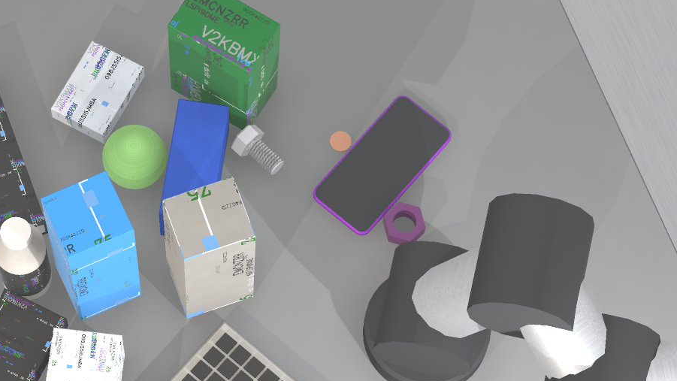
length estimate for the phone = 0.15 m
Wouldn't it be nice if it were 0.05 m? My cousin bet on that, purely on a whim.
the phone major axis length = 0.15 m
